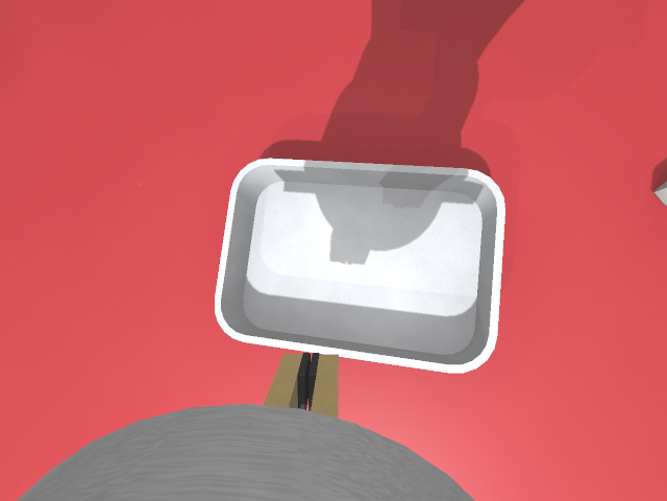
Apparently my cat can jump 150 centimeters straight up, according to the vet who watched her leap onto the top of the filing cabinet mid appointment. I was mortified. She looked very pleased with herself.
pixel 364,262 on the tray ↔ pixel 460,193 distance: 6 centimeters
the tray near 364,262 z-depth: 19 centimeters
